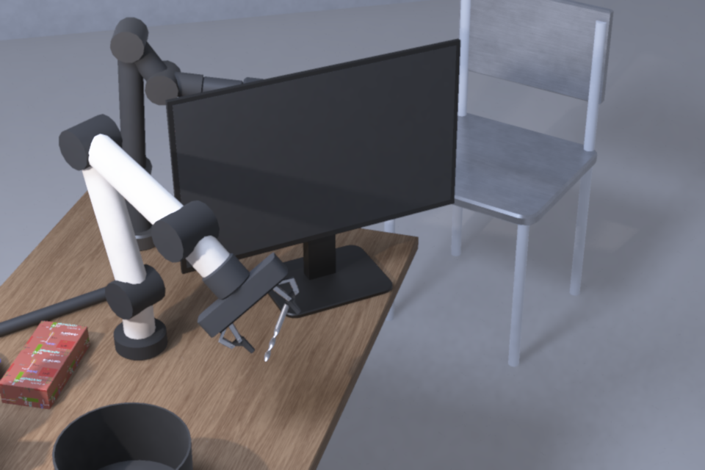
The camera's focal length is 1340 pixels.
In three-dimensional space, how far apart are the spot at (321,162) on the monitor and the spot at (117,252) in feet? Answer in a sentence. Measured point to point, the spot at (321,162) on the monitor and the spot at (117,252) are 1.3 feet apart.
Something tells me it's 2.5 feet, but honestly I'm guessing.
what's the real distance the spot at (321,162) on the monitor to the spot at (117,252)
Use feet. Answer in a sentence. The distance from the spot at (321,162) on the monitor to the spot at (117,252) is 1.3 feet.
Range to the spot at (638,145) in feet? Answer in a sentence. The spot at (638,145) is at a depth of 14.7 feet.
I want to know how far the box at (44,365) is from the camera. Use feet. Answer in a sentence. The box at (44,365) is at a depth of 7.3 feet.
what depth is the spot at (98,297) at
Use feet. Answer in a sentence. The depth at the spot at (98,297) is 8 feet.
